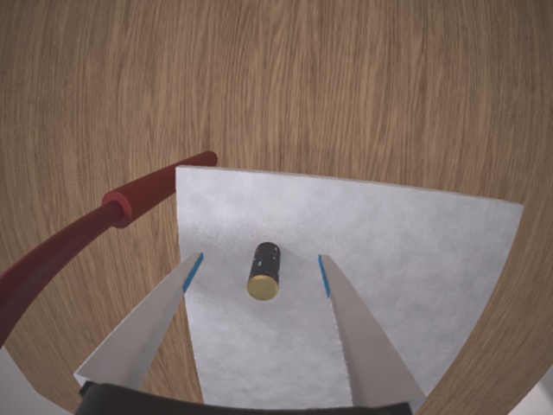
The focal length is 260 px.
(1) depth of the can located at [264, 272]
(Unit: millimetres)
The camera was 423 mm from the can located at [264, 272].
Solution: 423
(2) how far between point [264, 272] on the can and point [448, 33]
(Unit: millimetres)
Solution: 1467
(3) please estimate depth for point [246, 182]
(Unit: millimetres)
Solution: 502
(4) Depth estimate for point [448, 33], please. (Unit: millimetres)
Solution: 953
